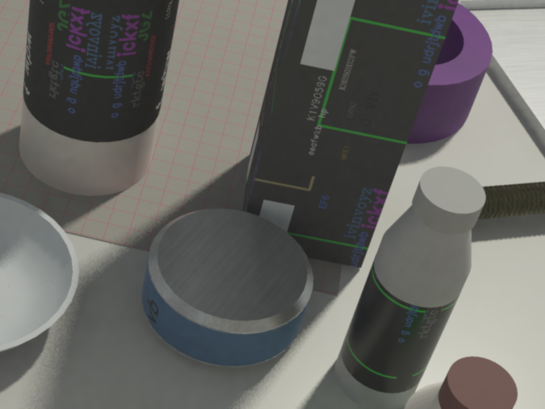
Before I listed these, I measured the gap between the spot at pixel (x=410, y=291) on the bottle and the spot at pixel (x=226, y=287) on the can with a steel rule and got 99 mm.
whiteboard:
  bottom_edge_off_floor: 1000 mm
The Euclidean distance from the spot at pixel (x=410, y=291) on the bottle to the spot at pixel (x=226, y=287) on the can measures 99 mm.
